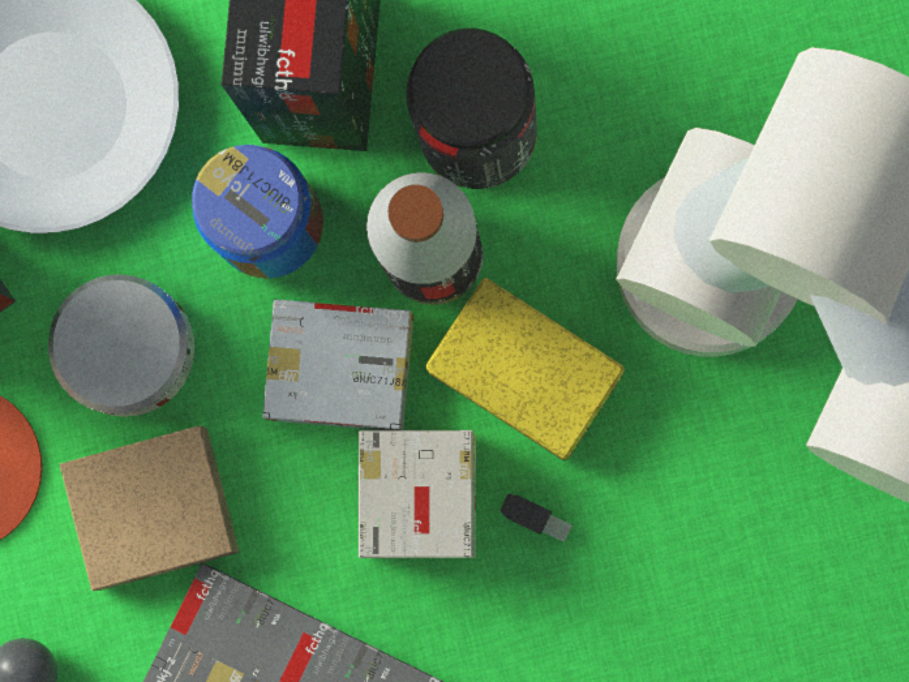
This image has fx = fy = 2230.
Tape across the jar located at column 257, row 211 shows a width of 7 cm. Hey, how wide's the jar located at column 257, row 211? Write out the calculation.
Actual size ≈ 7.0 cm (as stated)
Answer: 7.0 cm
